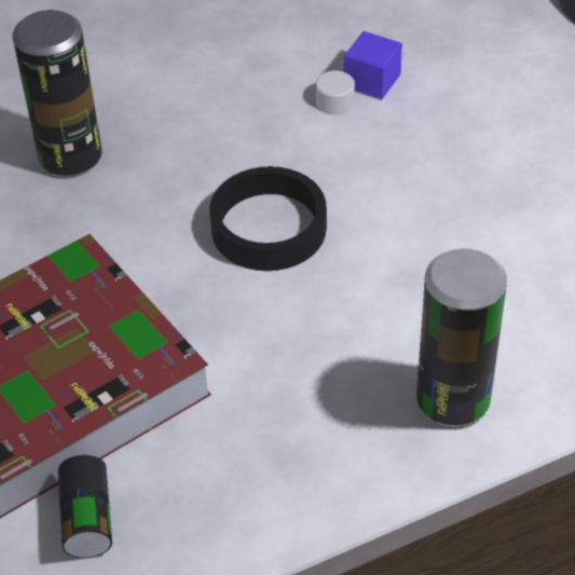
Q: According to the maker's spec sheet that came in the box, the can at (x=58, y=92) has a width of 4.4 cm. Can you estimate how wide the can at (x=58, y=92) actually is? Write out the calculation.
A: Real size ≈ 4.4 cm, as given
So the width is 4.4 cm.
